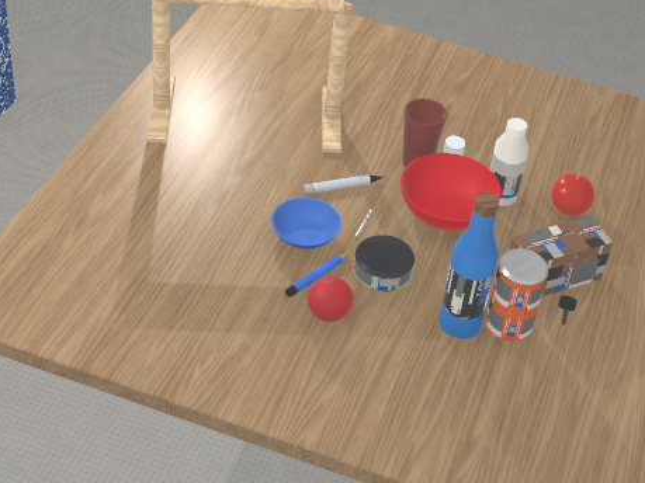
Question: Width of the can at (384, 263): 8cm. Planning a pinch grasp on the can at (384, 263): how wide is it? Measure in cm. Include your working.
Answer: True span = 8.0 cm (as stated)
Answer: 8.0 cm
